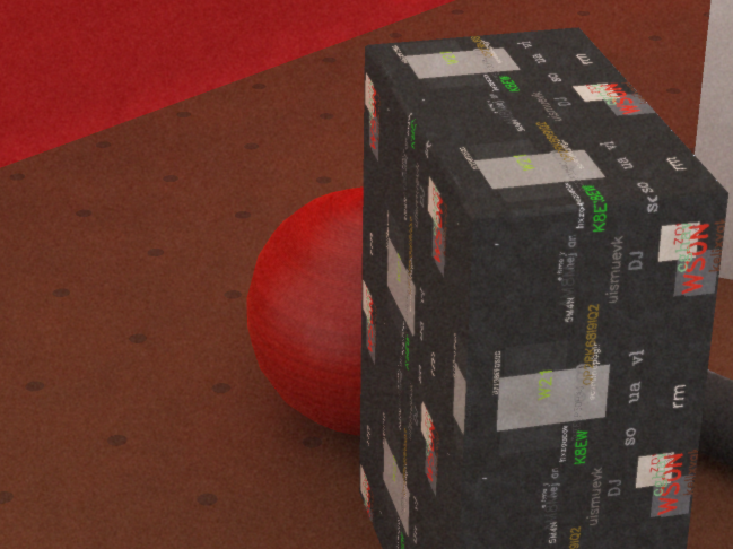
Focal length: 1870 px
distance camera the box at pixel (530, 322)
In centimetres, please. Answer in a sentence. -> The depth is 43 centimetres.
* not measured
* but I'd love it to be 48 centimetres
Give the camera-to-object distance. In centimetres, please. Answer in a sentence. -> That's 43 centimetres.
